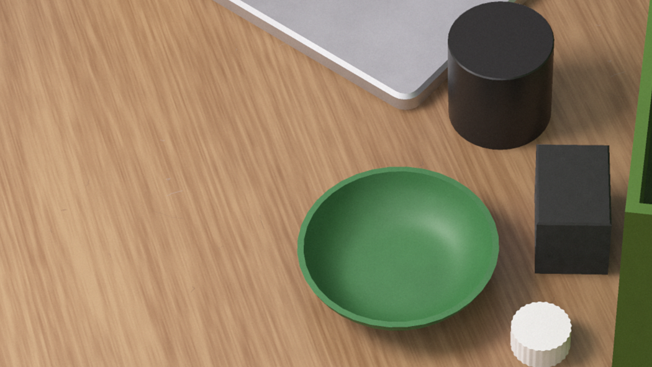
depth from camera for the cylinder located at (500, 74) ~43.9 inches
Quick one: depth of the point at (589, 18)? ~47.5 inches
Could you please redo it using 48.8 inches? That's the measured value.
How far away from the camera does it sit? 48.8 inches
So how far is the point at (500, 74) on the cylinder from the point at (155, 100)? ~7.4 inches
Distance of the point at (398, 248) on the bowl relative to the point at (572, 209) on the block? ~3.6 inches
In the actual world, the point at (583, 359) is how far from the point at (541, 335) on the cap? ~1 inch
